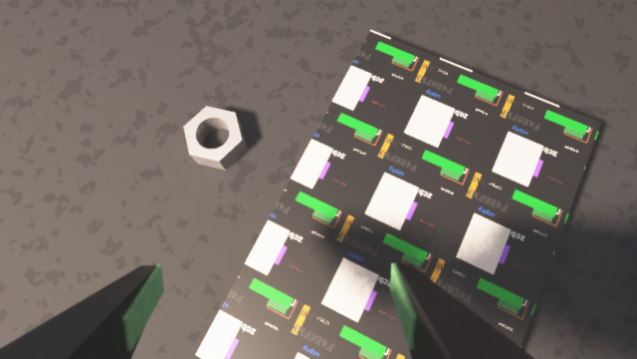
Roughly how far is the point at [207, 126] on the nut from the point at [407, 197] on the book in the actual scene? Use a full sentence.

The point at [207, 126] on the nut and the point at [407, 197] on the book are 130 mm apart.

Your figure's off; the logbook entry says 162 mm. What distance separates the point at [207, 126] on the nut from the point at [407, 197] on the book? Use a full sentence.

The Euclidean distance from the point at [207, 126] on the nut to the point at [407, 197] on the book measures 162 mm.

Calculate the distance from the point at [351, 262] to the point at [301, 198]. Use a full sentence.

The direct distance between the point at [351, 262] and the point at [301, 198] works out to 57 mm.

